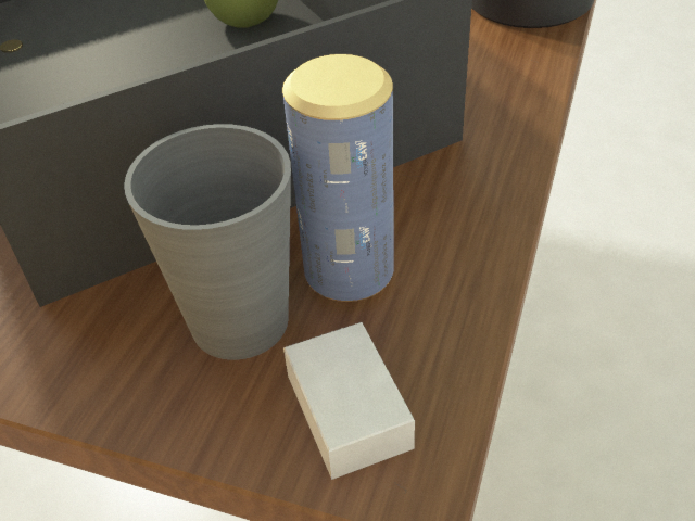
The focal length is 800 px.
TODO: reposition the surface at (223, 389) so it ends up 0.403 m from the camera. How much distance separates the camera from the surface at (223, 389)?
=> 0.423 m
